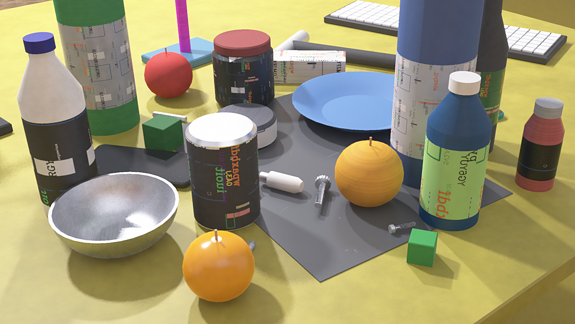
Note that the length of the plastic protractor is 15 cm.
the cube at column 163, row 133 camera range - 84.5 cm.
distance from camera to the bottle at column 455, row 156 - 66.1 cm.
